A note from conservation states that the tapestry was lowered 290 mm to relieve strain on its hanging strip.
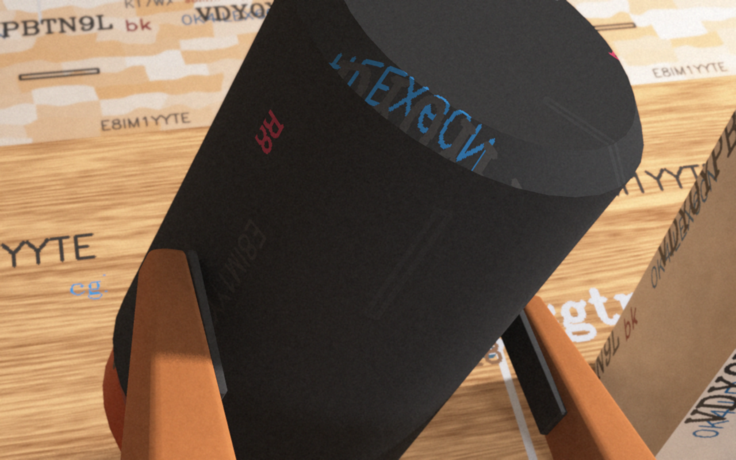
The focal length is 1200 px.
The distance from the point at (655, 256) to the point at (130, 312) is 208 mm.
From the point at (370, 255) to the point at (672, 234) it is 204 mm.
